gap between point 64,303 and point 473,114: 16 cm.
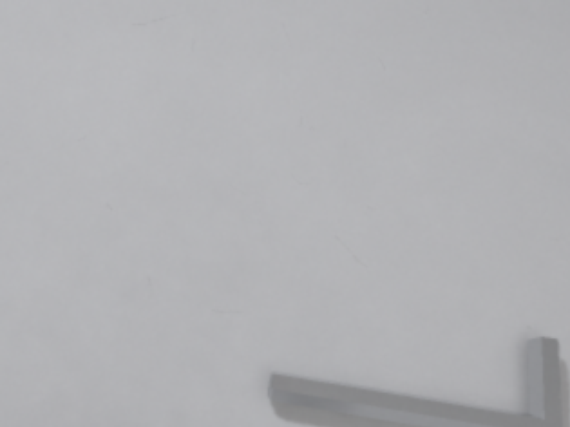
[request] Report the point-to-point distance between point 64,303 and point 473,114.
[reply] 16 cm.
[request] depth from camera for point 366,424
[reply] Around 25 cm.
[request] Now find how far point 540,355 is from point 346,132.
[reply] Around 9.7 cm.
